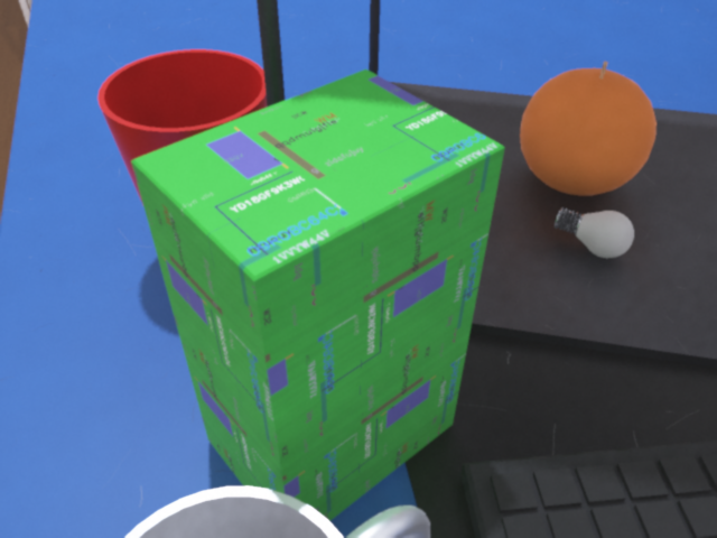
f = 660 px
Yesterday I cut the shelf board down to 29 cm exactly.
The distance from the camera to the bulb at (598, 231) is 38 cm.
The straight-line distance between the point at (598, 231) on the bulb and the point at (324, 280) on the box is 25 cm.
